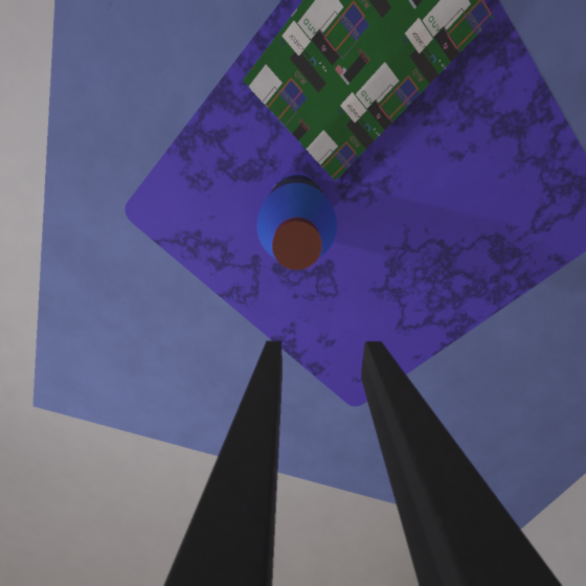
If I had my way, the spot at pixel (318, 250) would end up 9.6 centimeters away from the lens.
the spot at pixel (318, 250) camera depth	18.8 centimeters.
